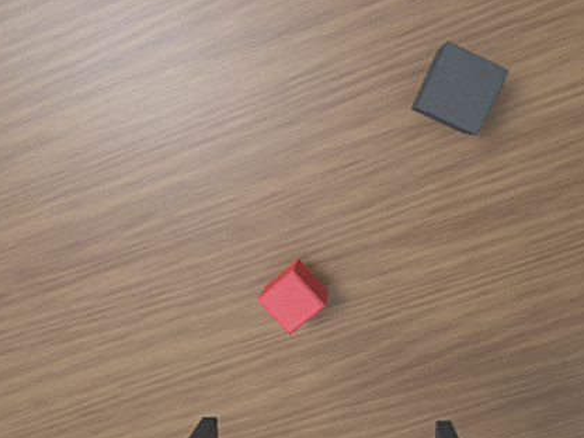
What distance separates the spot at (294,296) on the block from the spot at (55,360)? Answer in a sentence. Going straight from the spot at (294,296) on the block to the spot at (55,360) covers 0.172 m.
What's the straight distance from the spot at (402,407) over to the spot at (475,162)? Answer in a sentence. Going straight from the spot at (402,407) to the spot at (475,162) covers 0.162 m.
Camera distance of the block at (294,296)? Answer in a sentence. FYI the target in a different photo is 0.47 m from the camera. The distance between the lens and the block at (294,296) is 0.266 m.
